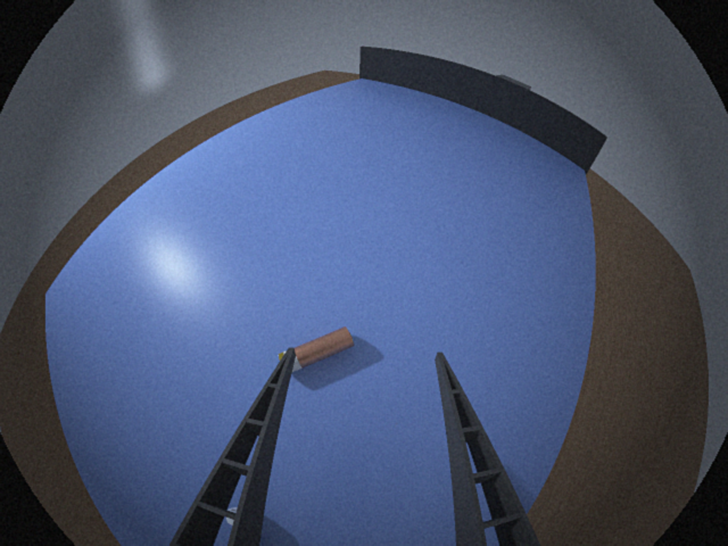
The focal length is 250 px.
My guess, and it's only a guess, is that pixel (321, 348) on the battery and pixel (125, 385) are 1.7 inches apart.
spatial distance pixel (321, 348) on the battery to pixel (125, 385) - 10.7 inches.
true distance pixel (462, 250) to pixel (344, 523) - 13.3 inches.
